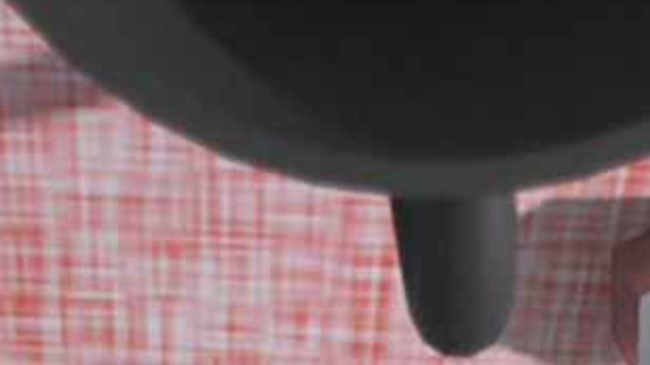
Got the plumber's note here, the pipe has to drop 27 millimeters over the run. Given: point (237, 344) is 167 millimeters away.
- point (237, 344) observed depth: 167 millimeters
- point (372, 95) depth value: 73 millimeters
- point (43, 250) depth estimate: 158 millimeters
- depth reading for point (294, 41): 81 millimeters
